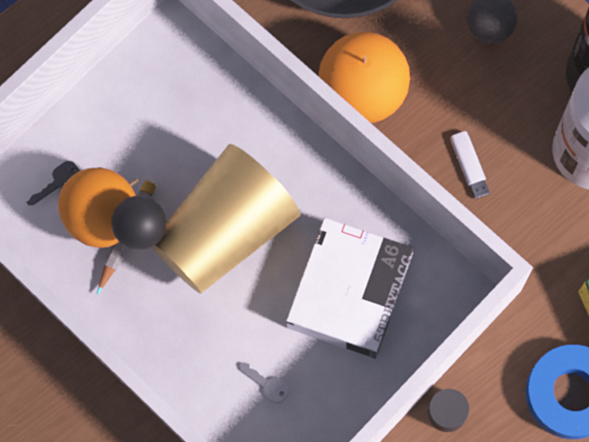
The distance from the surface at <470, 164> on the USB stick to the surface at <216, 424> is 280 mm.
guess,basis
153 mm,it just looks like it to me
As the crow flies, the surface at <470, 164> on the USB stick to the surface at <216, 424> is 280 mm.
